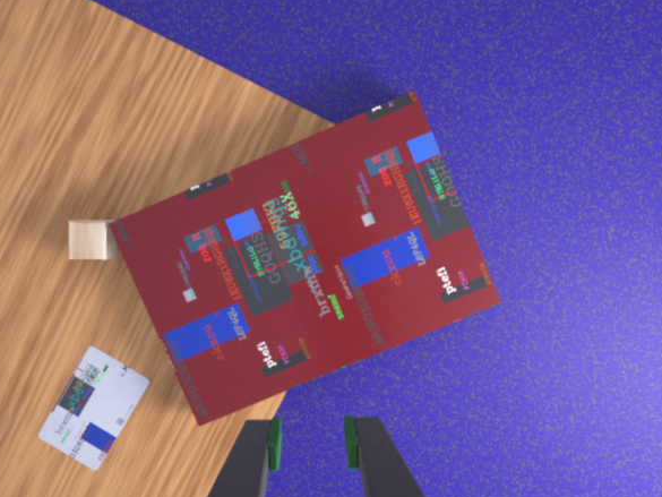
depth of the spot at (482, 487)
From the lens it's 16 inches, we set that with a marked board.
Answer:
16 inches
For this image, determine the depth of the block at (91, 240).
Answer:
14.4 inches
